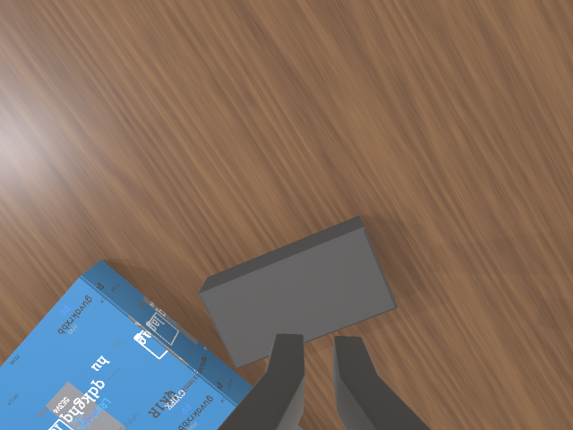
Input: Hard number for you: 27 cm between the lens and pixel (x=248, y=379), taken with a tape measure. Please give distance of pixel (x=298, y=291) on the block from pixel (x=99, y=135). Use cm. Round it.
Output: 13 cm
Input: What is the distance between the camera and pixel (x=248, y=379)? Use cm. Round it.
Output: 27 cm
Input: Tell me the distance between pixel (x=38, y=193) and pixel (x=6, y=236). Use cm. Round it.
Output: 3 cm
